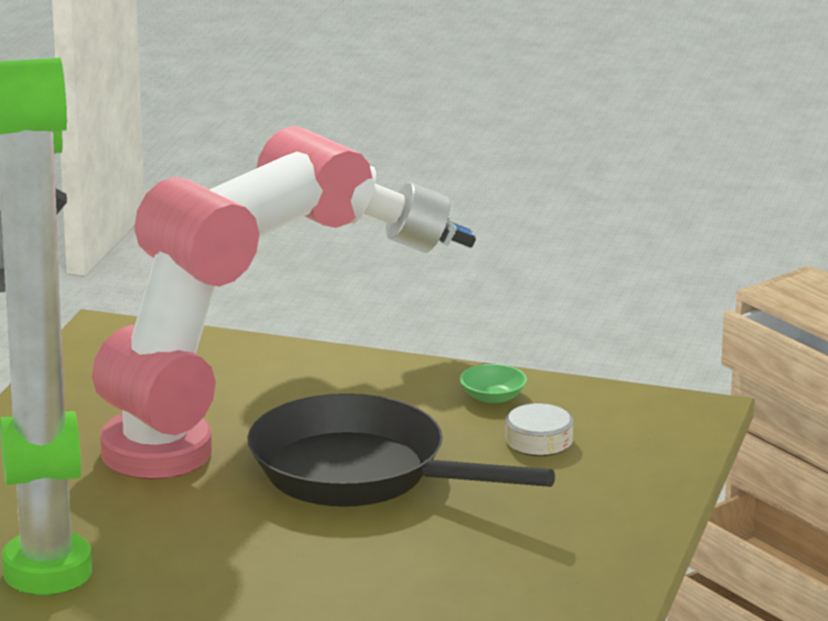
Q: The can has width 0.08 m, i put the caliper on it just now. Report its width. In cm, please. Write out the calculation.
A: Physical size ≈ 8.0 cm (your figure)
So the width is 8.0 cm.
